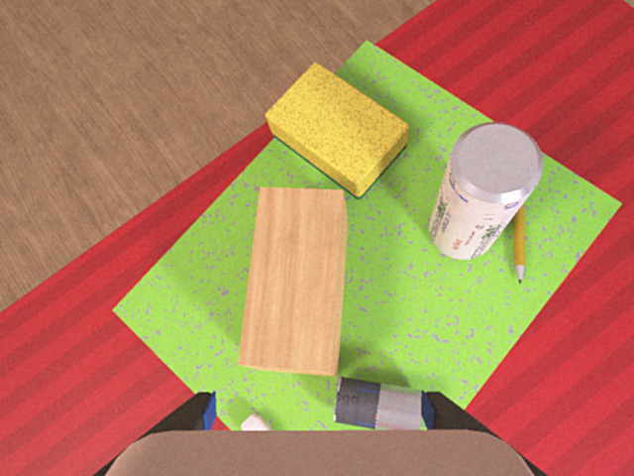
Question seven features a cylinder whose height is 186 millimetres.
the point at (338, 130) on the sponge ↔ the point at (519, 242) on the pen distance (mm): 172
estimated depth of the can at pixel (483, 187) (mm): 293
